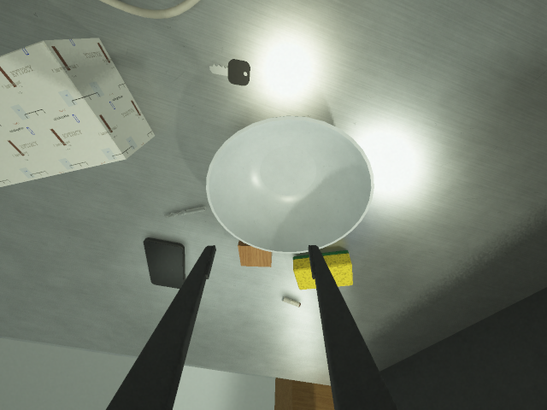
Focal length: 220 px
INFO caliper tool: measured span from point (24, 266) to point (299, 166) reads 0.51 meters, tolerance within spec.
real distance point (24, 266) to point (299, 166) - 0.51 meters
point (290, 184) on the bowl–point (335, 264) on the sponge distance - 0.14 meters
